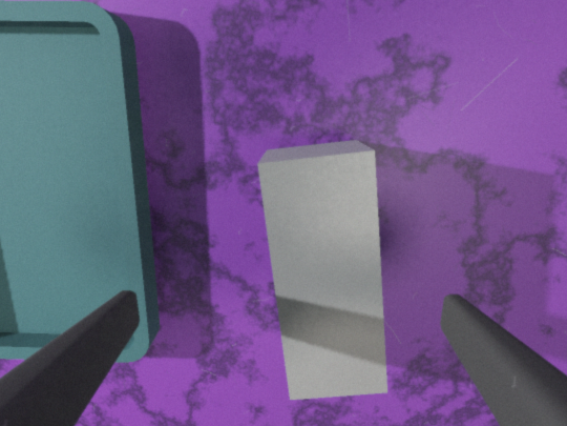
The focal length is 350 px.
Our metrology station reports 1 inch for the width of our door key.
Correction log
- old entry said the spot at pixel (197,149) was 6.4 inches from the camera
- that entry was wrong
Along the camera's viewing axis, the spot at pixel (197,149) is 6.3 inches out.
